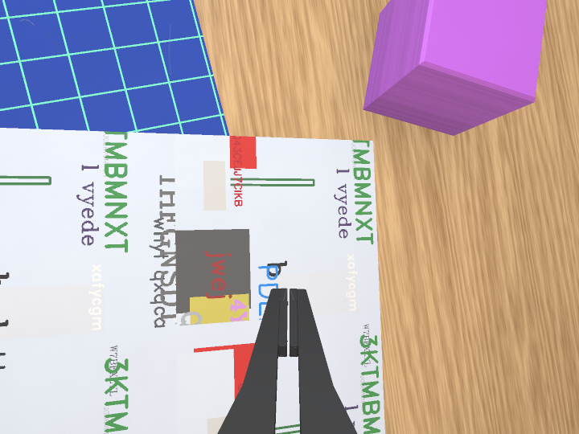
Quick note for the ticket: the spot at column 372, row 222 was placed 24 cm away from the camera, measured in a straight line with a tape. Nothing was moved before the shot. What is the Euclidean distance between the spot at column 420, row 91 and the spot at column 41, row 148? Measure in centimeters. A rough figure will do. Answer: 21 cm
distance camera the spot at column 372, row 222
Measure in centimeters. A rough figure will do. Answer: 24 cm
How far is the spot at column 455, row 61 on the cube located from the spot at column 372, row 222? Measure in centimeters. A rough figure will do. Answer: 10 cm
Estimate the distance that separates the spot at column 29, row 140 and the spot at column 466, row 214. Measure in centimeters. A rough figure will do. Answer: 27 cm
